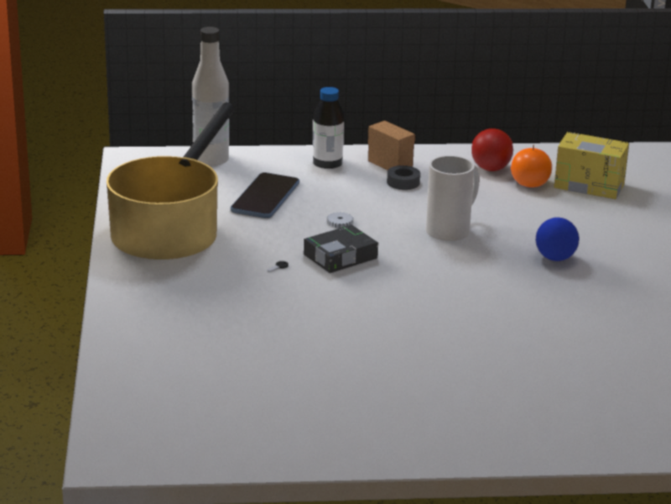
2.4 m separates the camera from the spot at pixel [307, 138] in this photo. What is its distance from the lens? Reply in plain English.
The camera is separated from the spot at pixel [307, 138] by 2.4 m.
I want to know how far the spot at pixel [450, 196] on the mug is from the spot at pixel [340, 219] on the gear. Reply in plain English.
Measured in 3D, the distance from the spot at pixel [450, 196] on the mug to the spot at pixel [340, 219] on the gear is 0.14 m.
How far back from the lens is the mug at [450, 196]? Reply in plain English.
Along the camera's viewing axis, the mug at [450, 196] is 1.89 m out.
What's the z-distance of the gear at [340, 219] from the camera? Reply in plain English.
Relative to the camera, the gear at [340, 219] sits at a depth of 1.95 m.
